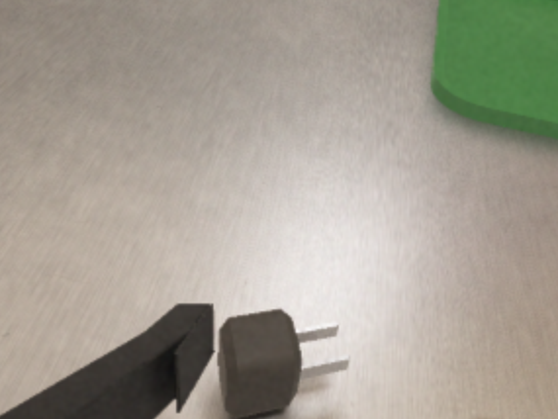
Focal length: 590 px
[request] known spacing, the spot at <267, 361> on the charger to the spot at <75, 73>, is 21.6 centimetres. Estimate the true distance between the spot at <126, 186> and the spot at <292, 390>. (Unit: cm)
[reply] 12.4 centimetres
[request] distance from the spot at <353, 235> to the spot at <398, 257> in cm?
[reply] 2.2 centimetres
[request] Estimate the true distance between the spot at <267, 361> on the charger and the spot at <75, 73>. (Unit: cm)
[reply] 21.6 centimetres
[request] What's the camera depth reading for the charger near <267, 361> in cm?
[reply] 18.3 centimetres
